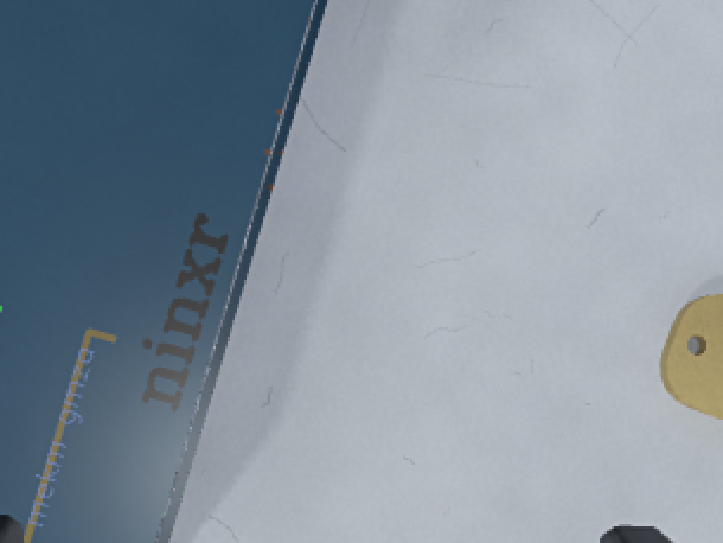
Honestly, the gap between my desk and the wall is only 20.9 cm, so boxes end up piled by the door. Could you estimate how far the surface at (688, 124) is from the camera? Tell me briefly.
Seen from the camera, the surface at (688, 124) lies at a depth of 19.6 cm.
